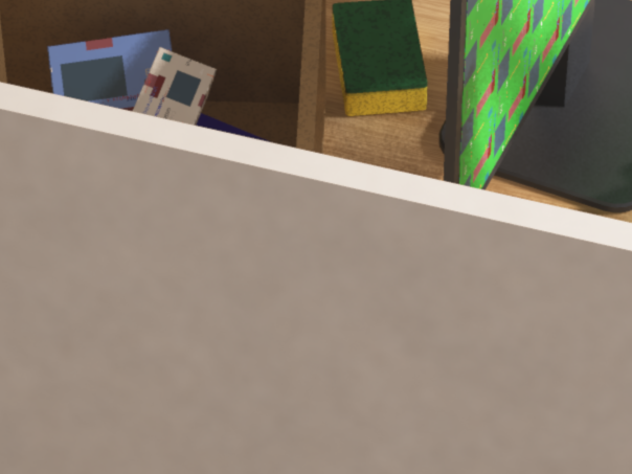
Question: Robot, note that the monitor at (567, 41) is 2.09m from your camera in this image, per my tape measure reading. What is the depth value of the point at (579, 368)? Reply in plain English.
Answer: The point at (579, 368) has a depth from the camera of 1.63m.

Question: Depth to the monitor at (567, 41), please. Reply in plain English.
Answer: The z-distance from the camera to the monitor at (567, 41) is 2.09m.

